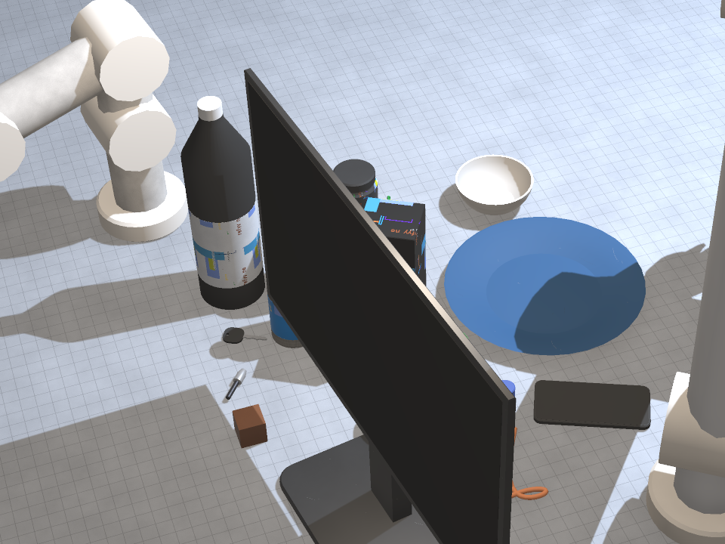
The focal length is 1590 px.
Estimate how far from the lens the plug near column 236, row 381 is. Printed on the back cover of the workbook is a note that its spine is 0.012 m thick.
2.02 m

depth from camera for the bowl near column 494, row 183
2.28 m

